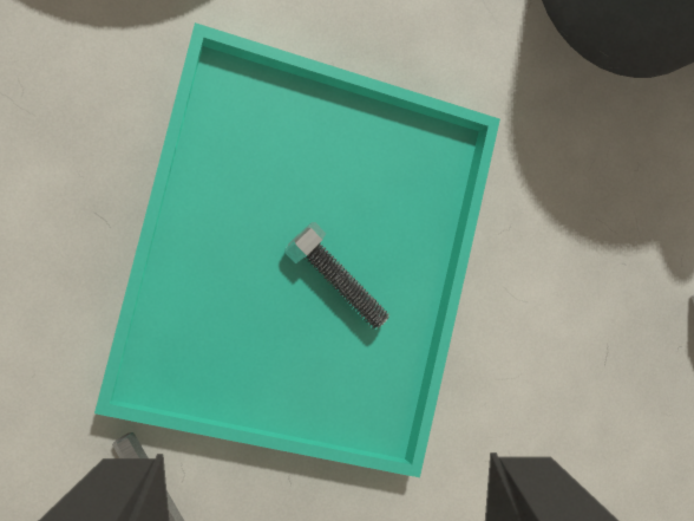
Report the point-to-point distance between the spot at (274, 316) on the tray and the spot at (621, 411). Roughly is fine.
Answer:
Approx. 14cm
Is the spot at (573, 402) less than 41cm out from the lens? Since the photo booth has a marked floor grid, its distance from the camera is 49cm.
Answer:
No
